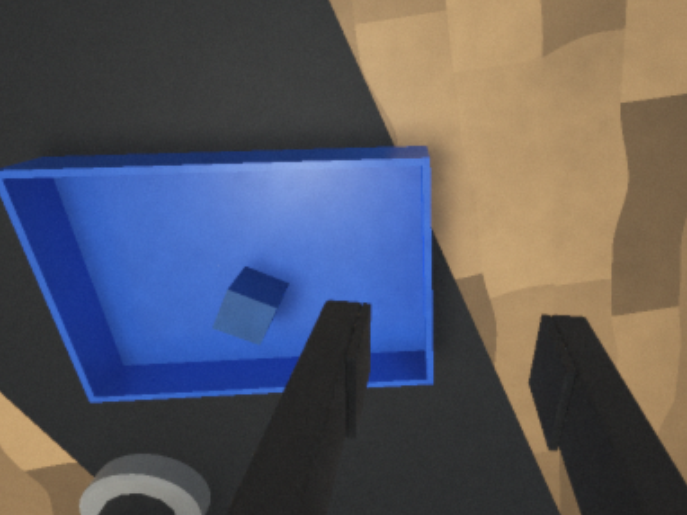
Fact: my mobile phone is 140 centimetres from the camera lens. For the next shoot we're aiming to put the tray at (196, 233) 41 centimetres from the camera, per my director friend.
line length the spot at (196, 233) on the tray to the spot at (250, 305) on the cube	6 centimetres.
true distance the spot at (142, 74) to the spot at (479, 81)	18 centimetres.
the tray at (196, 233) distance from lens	28 centimetres.
